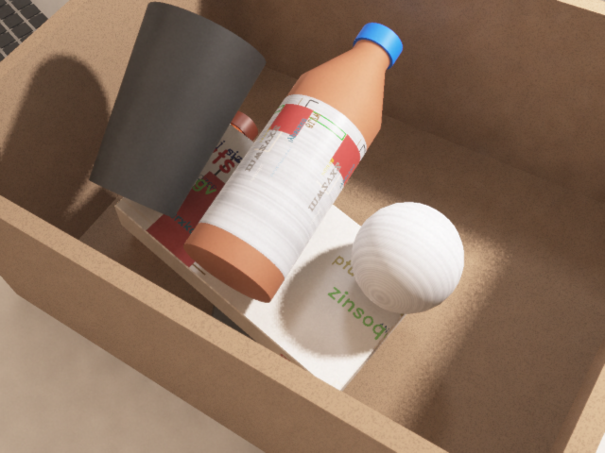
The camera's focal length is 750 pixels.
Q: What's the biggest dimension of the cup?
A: 11.2 cm
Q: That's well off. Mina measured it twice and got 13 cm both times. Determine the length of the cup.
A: 13 cm
